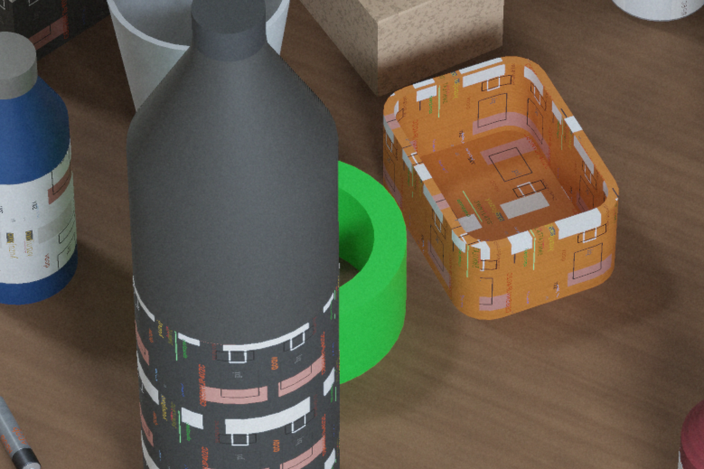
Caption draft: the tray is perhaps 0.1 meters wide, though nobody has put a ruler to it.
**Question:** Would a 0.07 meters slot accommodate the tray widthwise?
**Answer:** no

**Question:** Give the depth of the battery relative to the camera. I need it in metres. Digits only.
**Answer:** 2.16

